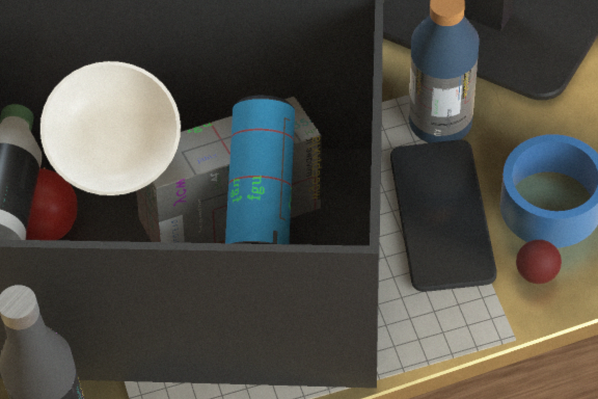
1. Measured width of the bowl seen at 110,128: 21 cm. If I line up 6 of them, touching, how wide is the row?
It works out to 126 cm.
